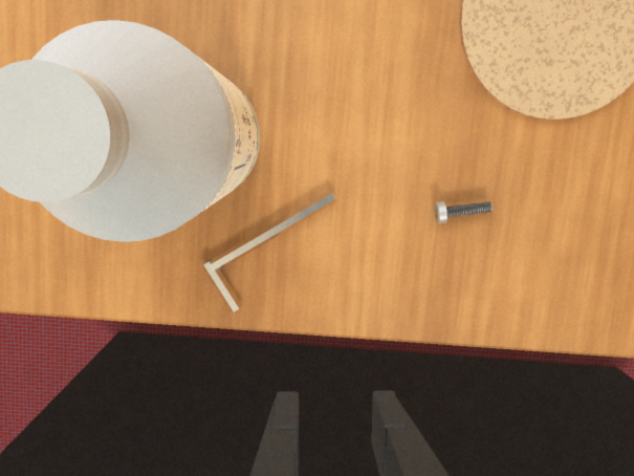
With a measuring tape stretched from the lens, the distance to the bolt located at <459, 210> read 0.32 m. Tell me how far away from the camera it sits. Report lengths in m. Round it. 0.32 m
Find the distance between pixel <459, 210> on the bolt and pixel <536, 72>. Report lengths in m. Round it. 0.09 m
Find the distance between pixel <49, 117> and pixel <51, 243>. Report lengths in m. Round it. 0.22 m
